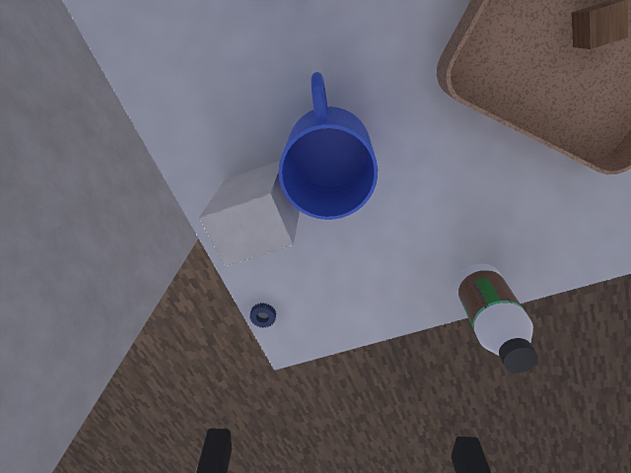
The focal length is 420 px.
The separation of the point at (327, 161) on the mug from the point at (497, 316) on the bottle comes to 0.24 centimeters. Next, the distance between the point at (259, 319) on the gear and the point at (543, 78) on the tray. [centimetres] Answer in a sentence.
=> My estimate is 39.9 centimeters.
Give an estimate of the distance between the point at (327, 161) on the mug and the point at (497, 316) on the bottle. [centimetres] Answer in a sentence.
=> It looks closer to 22.5 centimeters, so I'd double-check that 0.24 centimeters.
